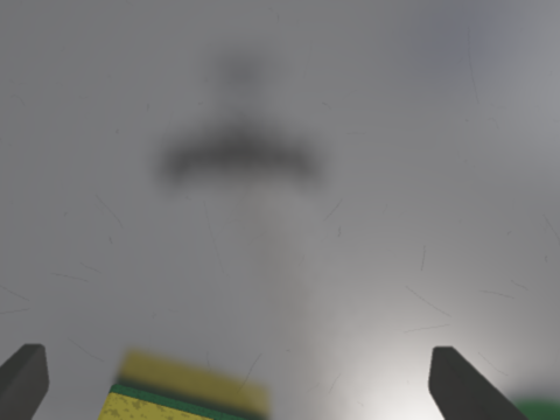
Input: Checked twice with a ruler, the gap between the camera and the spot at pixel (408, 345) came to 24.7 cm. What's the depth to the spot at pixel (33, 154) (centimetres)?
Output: It's 20.5 cm away.
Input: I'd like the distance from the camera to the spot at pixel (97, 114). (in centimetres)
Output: Depth: 20.3 cm.
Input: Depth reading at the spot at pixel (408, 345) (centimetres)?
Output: Based on your figure, 24.7 cm.
